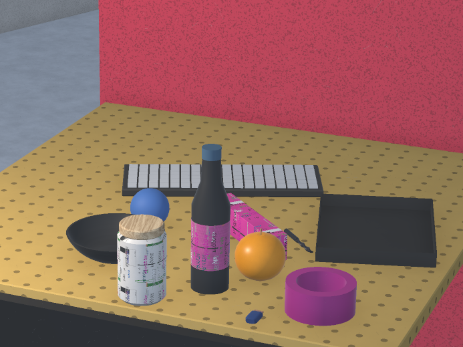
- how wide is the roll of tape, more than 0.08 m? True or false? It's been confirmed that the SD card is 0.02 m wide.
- true
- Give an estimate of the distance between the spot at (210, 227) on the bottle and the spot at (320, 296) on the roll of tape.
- It comes to 0.2 m.
